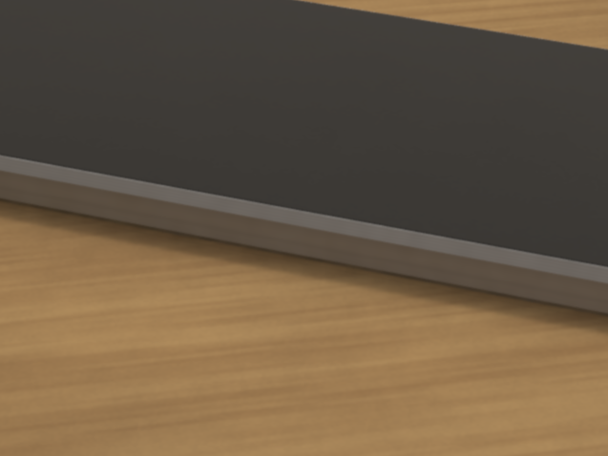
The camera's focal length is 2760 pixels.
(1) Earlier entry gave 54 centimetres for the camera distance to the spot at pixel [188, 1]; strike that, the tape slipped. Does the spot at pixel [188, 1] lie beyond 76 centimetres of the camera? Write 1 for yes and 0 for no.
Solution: 0
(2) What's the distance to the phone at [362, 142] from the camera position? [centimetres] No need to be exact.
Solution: 43 centimetres
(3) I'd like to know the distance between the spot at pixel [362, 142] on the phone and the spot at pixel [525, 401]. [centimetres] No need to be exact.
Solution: 6 centimetres
